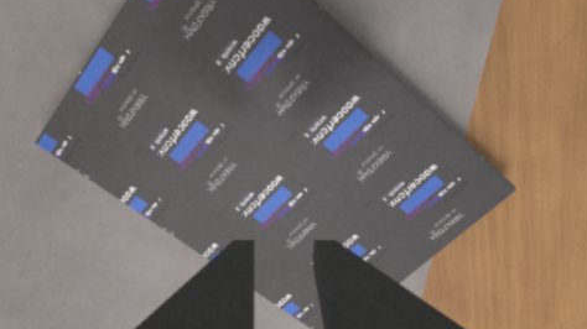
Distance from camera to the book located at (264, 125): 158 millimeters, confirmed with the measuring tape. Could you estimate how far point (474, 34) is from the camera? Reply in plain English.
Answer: 158 millimeters from the camera.
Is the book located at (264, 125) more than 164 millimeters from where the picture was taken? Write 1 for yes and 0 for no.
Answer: 0
